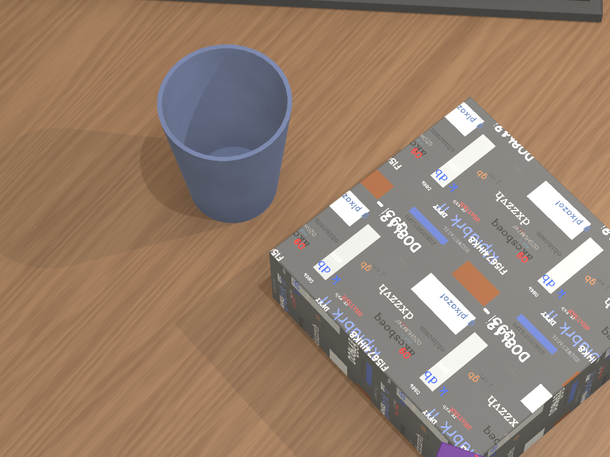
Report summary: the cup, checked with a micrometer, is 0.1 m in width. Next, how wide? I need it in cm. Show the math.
Real size = 10.0 cm (given)
No estimate is needed, so the answer is 10.0 cm.
